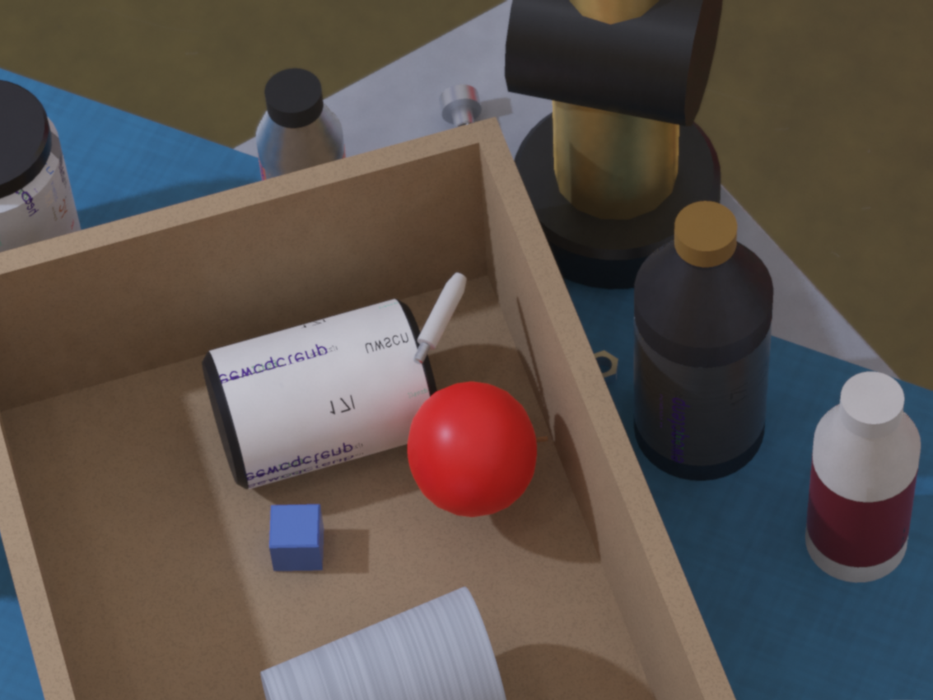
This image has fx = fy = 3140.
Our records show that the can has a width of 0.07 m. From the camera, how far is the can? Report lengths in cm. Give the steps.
Physical size ≈ 7.0 cm (as stated)
Opposite edges: (303, 325), (342, 461)
Size in the image = sqrt((342 - 303)^2 + (461 - 325)^2) = 141 px
Distance from the camera = focal length * physical size / size in the image = 3140 * 7.0 / 141 = 155.9 cm
